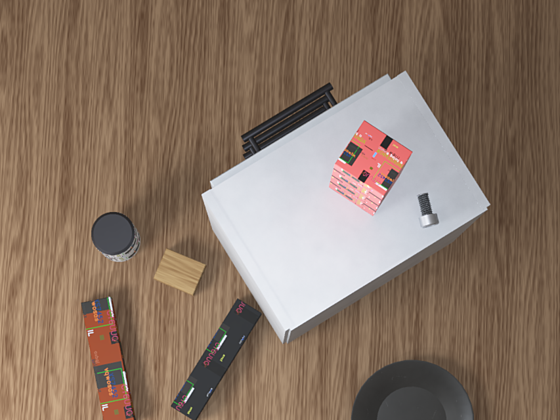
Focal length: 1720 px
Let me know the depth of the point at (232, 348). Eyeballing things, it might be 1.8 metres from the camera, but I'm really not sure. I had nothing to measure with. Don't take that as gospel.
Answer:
2.65 metres.
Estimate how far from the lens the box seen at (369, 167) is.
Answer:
2.06 metres.
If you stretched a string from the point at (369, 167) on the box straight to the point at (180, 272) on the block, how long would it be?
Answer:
0.67 metres.
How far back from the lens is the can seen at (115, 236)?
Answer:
2.59 metres.
